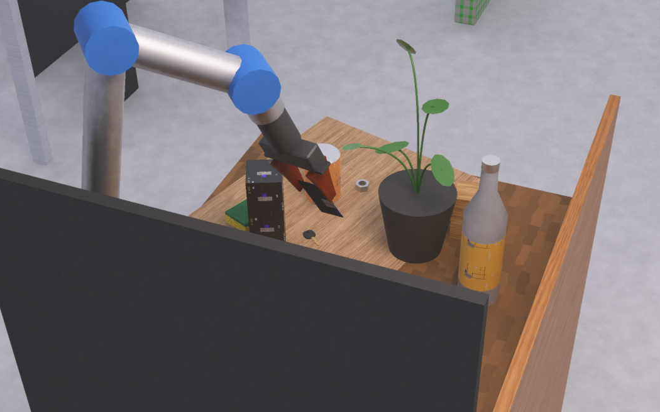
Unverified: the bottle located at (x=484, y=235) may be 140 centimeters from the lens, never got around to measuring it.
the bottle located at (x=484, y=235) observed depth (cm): 173
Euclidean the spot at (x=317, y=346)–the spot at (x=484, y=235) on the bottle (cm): 54
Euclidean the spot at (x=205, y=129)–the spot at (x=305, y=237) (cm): 163
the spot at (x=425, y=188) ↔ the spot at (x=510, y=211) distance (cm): 25
